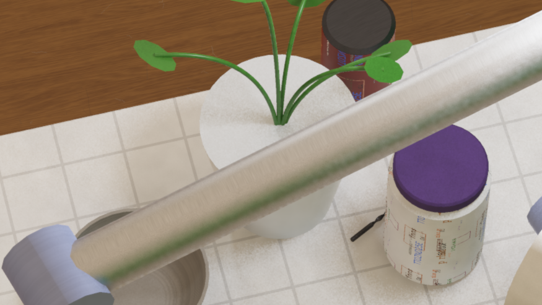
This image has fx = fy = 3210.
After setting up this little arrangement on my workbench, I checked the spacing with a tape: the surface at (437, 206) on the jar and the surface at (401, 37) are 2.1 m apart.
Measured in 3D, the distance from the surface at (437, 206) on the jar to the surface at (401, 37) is 2.1 m.
